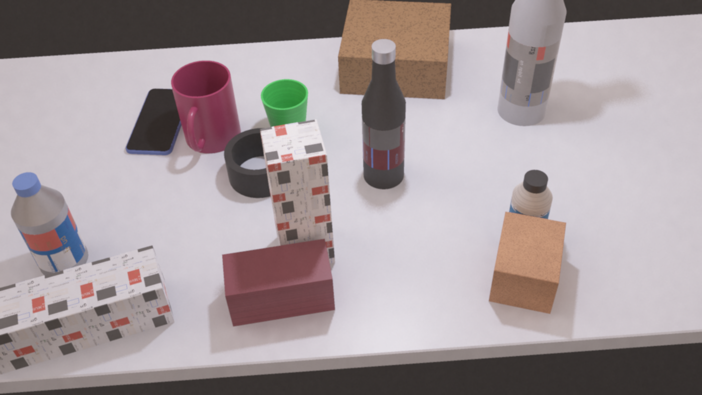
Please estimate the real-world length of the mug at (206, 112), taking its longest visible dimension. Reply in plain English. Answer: Estimated 0.14 meters.
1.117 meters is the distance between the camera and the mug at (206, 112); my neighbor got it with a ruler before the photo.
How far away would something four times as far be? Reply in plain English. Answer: Going by the figure you gave, it's 4.468 meters.
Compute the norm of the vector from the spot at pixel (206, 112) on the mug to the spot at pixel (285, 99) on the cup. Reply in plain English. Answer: It comes to 0.132 meters.
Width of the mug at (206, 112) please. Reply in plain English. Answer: 0.085 meters
